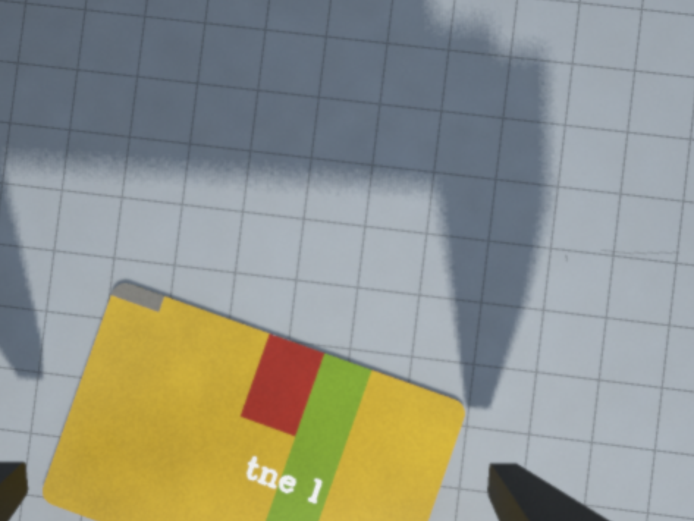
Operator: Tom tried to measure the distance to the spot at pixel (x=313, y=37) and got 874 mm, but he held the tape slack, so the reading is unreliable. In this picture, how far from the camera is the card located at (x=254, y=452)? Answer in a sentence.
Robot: The distance from the camera to the card located at (x=254, y=452) is 147 mm.
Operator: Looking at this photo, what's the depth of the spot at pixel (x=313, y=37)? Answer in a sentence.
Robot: Measured from the camera, the spot at pixel (x=313, y=37) is 155 mm away.
